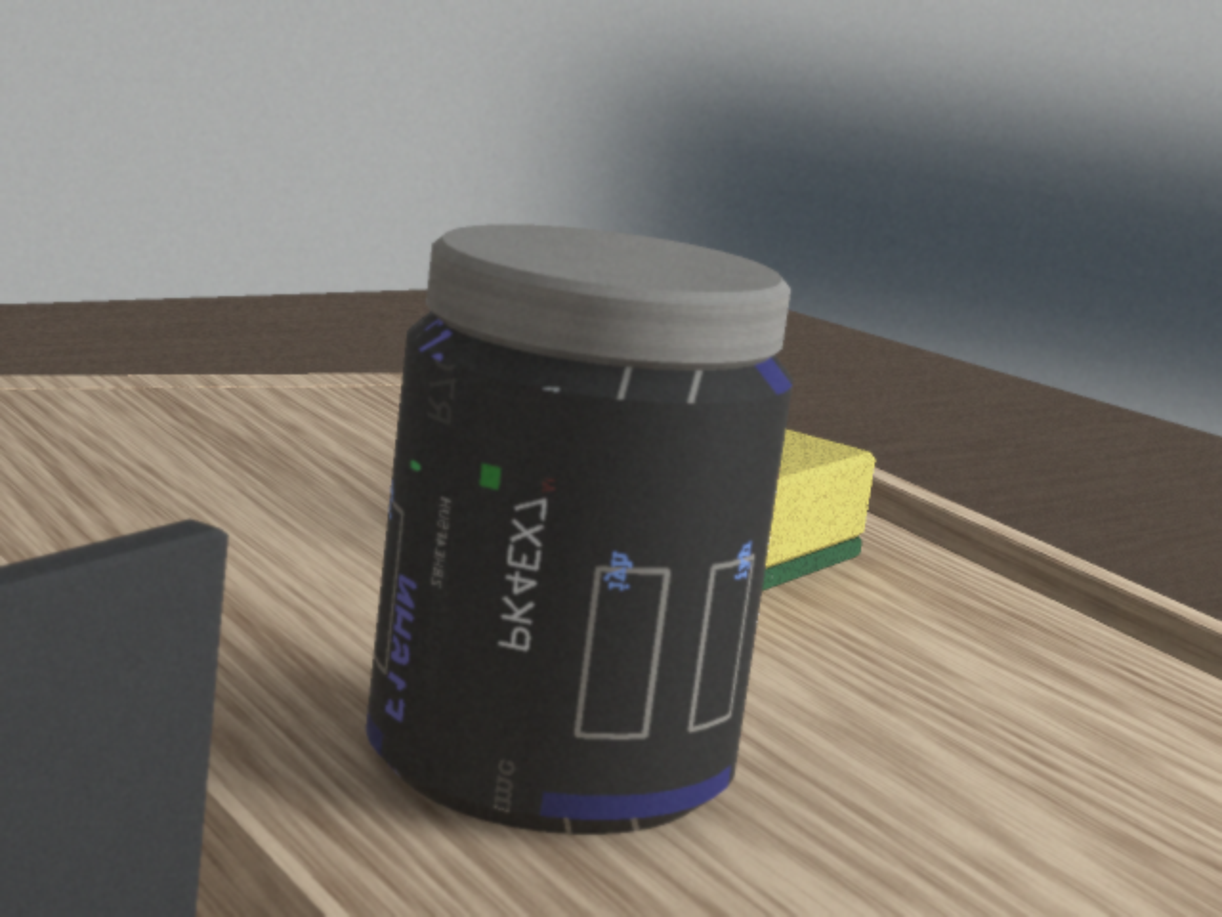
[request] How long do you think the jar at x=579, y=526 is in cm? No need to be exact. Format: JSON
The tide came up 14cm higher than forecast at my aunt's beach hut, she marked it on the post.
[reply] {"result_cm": 12}
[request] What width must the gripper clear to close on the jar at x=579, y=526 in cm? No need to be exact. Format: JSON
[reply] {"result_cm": 8}
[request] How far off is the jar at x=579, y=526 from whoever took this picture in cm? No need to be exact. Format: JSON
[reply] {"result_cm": 42}
